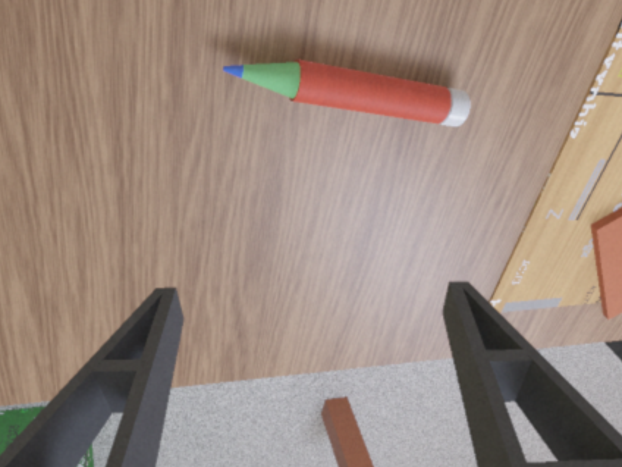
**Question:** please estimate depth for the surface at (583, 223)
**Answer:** Approximately 11.5 in

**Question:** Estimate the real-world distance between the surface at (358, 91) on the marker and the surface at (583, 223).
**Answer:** Approximately 6.9 in

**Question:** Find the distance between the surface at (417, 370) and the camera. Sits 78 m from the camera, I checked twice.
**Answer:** I think there's been a mix-up: it looks like 78.5 in, not 78 m.

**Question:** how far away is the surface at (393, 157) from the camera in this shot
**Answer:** Approximately 9.2 in

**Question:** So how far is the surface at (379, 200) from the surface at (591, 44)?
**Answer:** Approximately 4.5 in

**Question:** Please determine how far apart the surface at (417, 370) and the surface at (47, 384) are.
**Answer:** Approximately 73.6 in

